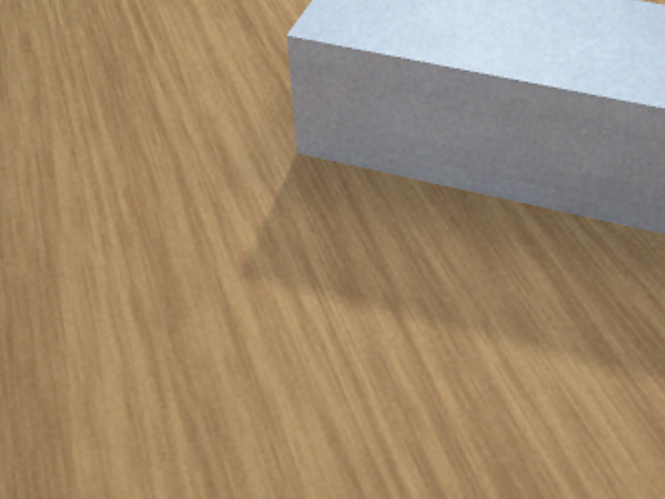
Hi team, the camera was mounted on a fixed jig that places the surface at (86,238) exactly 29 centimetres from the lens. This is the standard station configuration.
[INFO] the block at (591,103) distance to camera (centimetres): 25.7
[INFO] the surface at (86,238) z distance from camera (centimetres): 29
